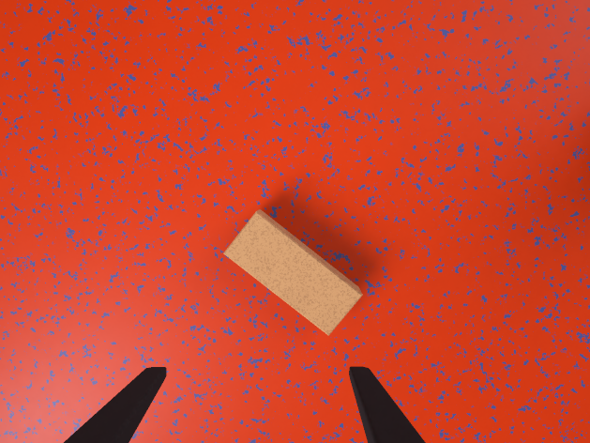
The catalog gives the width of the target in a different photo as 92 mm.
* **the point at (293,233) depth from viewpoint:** 252 mm.
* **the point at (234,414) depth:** 265 mm.
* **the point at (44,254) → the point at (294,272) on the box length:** 172 mm.
